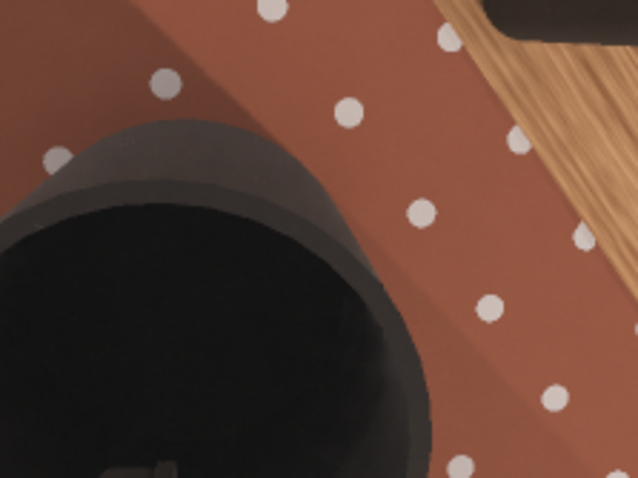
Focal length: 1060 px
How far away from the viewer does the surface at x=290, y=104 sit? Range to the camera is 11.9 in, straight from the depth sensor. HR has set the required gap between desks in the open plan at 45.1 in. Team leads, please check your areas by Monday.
11.9 in

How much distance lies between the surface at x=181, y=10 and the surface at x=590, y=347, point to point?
Roughly 6.2 in

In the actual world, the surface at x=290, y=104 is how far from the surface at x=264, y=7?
Roughly 1.1 in

